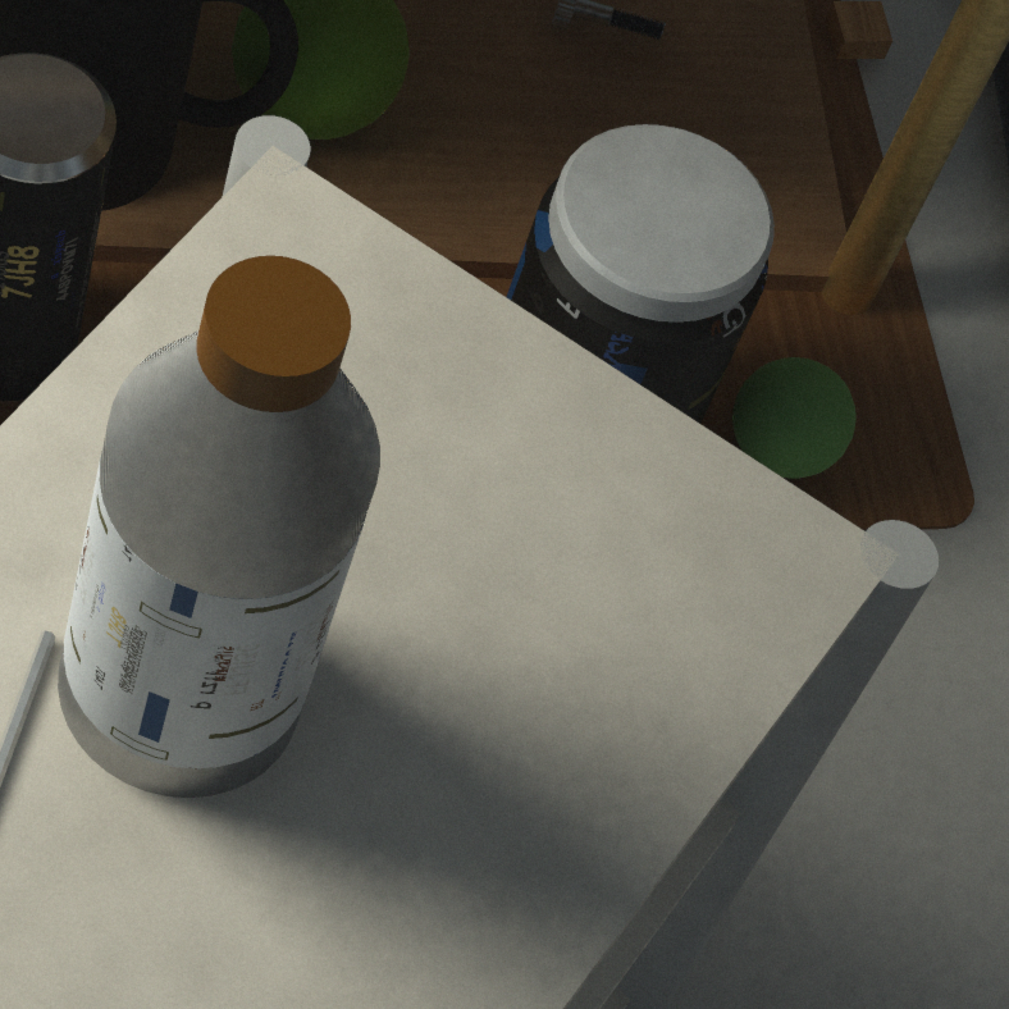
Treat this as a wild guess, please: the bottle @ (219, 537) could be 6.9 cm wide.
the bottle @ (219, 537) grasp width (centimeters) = 5.7
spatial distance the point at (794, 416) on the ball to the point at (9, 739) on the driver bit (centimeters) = 46
